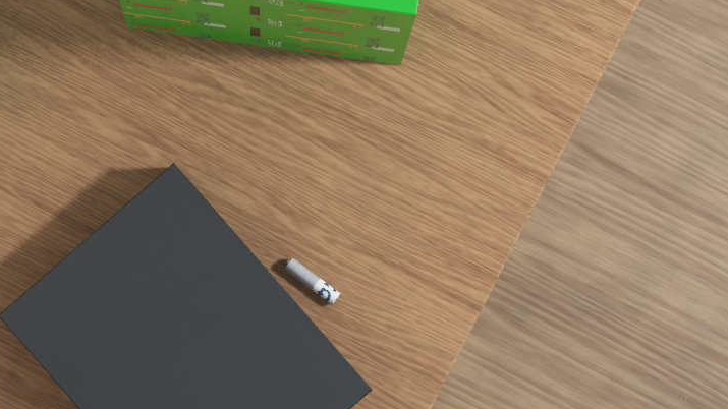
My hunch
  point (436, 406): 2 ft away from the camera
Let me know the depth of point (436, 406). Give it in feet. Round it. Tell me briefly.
About 12 ft from the camera.

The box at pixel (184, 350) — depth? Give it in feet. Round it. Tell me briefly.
I'd say 9 ft.

